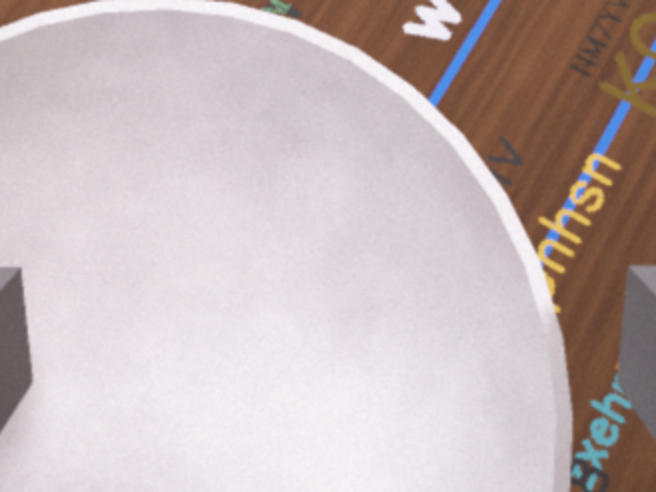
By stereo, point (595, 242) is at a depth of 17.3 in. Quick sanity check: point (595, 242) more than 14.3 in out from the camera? Yes
